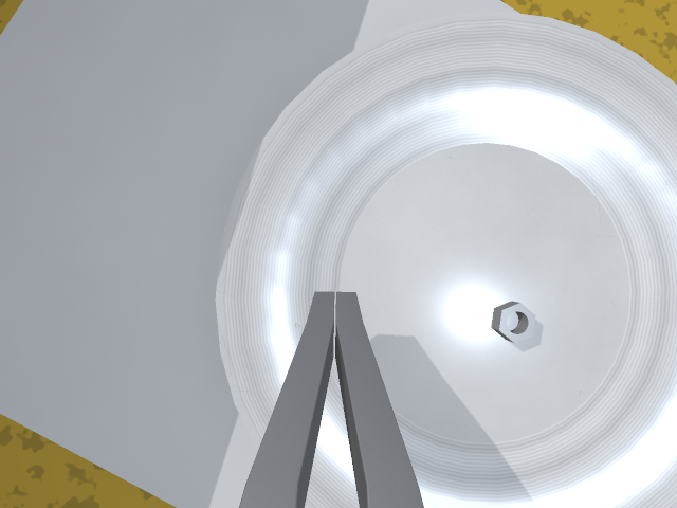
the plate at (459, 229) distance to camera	19.4 centimeters
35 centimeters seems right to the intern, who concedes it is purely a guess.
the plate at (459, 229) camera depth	19.4 centimeters
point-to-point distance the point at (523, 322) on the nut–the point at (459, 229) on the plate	5.2 centimeters
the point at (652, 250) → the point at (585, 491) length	11.6 centimeters
